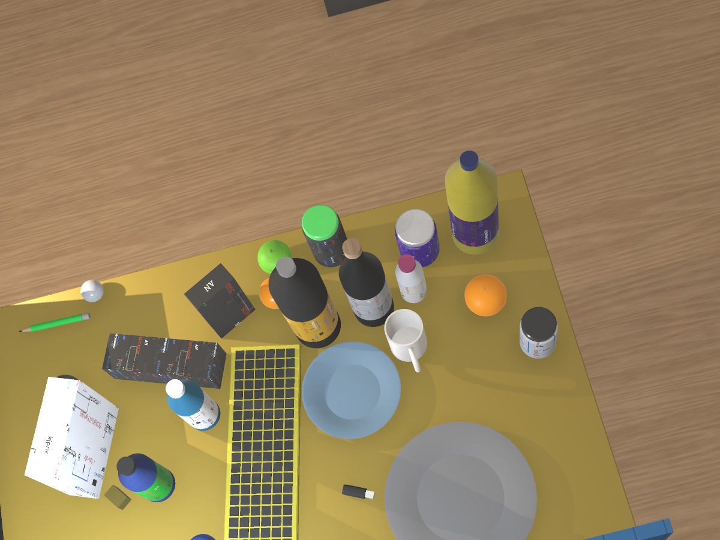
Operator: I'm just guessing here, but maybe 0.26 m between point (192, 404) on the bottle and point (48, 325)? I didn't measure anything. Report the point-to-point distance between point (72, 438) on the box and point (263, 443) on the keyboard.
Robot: Taking depth into account, point (72, 438) on the box and point (263, 443) on the keyboard are 0.33 m apart.
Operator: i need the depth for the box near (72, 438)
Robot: The box near (72, 438) has a depth from the camera of 1.84 m.
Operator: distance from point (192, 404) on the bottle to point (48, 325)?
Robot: The direct distance between point (192, 404) on the bottle and point (48, 325) works out to 0.41 m.
